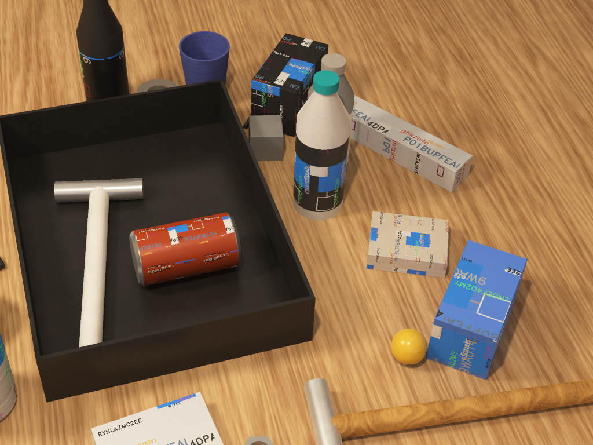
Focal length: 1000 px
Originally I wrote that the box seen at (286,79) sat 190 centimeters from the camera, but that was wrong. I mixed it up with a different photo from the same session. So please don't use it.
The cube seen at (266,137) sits 131.4 centimeters from the camera.
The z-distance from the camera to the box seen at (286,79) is 134.3 centimeters.
